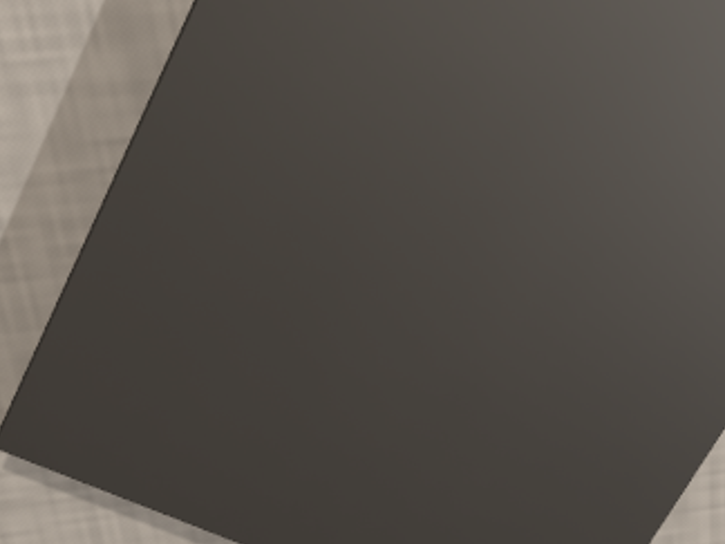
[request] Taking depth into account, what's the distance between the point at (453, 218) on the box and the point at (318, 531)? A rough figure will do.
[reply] around 8 centimeters
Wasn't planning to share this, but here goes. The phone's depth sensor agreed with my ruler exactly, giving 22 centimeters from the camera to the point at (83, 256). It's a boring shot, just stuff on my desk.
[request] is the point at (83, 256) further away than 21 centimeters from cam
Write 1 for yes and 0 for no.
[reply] 1
